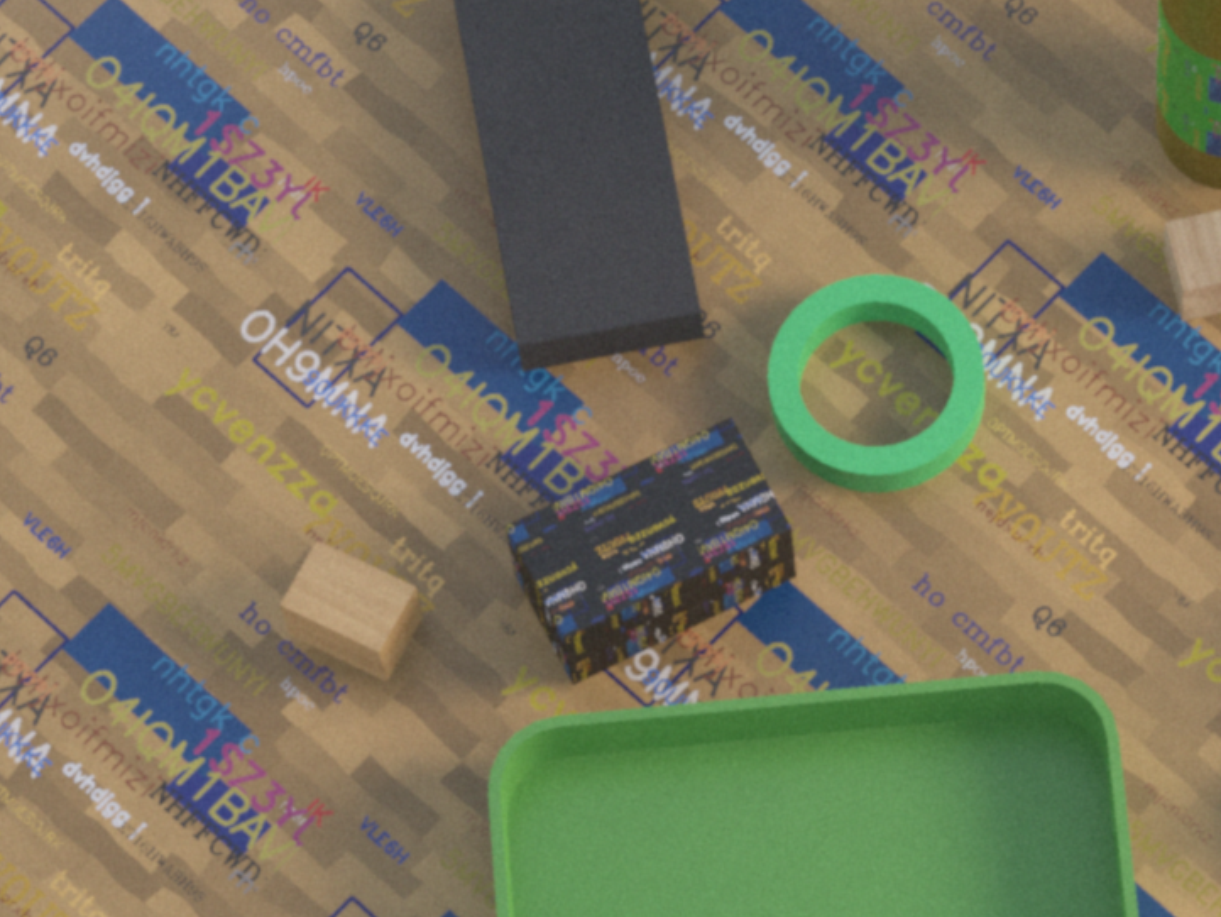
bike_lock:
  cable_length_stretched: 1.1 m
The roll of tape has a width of 0.1 m.
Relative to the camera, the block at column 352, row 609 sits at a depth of 3.41 m.
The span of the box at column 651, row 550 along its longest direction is 0.13 m.
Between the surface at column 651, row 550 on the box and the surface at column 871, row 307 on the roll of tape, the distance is 0.18 m.
